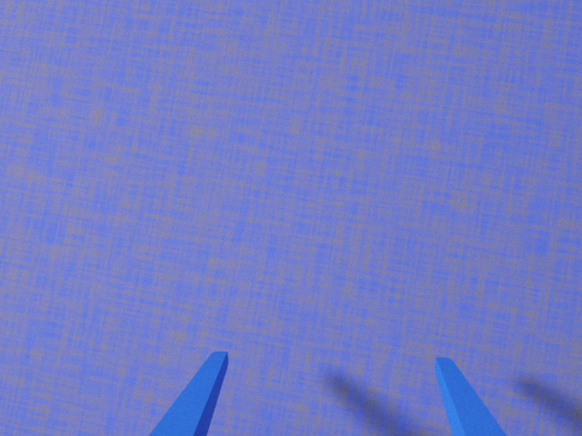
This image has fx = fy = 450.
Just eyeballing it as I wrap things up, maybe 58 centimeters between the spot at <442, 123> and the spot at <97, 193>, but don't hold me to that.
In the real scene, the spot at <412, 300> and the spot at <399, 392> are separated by 3 centimeters, point to point.
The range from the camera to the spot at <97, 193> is 18 centimeters.
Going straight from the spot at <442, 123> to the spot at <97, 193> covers 14 centimeters.
